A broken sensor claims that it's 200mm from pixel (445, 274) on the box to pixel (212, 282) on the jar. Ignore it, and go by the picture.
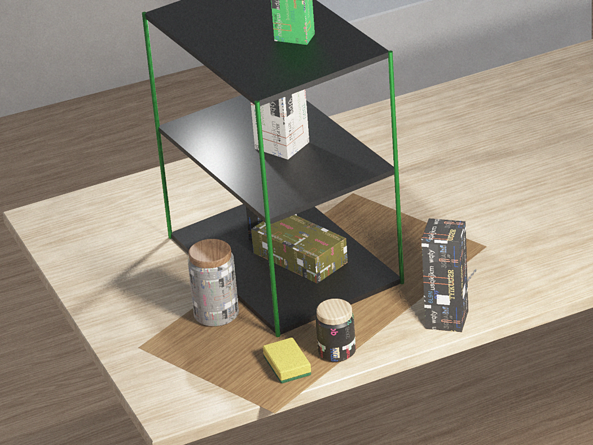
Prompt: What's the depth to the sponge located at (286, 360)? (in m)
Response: 4.13

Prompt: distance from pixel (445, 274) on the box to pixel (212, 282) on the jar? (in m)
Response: 0.42

